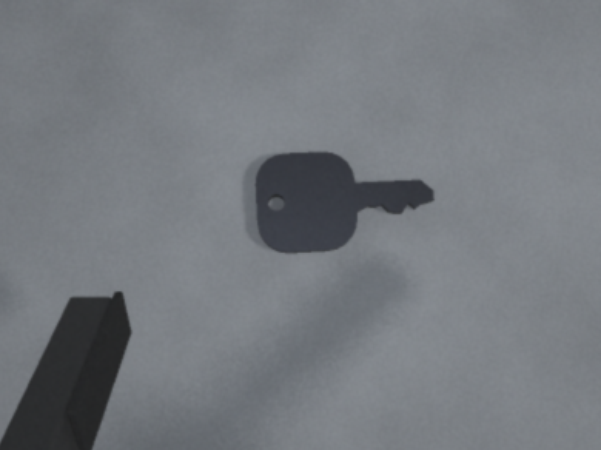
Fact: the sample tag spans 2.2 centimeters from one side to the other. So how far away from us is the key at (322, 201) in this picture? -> 15.9 centimeters
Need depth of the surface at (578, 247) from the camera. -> 16.3 centimeters
